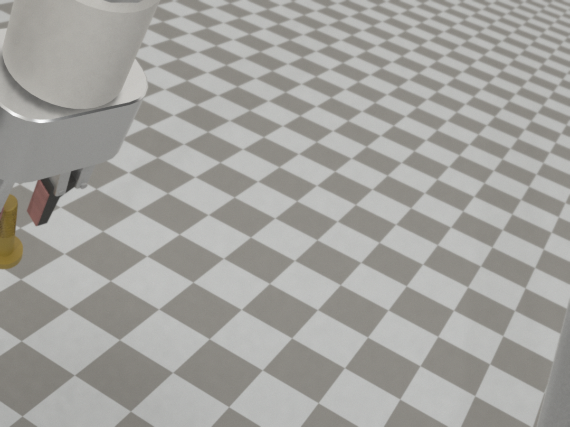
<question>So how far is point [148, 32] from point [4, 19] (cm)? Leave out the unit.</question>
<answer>19.9</answer>
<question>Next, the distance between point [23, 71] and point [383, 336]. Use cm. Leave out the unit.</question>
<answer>41.3</answer>
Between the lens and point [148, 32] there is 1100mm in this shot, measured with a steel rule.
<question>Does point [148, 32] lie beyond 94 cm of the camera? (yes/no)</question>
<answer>yes</answer>
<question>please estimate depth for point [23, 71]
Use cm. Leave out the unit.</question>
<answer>33.1</answer>
